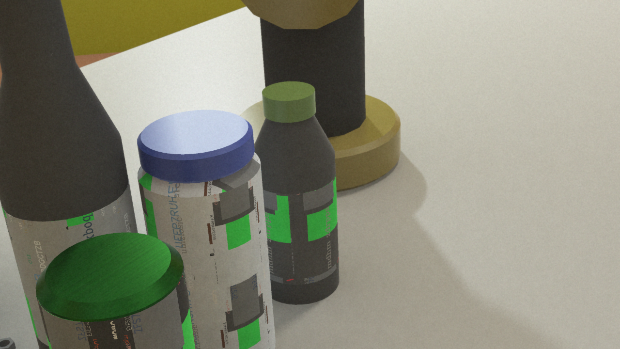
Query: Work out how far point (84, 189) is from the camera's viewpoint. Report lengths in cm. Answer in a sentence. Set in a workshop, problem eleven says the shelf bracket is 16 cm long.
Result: Point (84, 189) has a depth from the camera of 35 cm.
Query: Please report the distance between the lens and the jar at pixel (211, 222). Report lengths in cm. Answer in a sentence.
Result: The distance between the lens and the jar at pixel (211, 222) is 36.5 cm.
